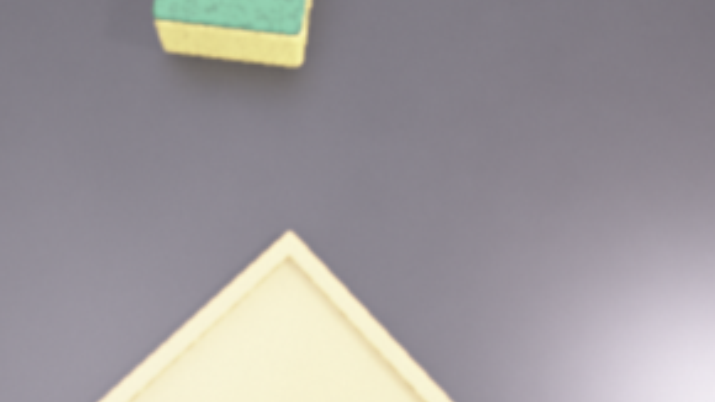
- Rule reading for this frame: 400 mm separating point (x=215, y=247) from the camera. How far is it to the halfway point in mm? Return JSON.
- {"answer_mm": 200}
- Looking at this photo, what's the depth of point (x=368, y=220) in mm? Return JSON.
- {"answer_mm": 410}
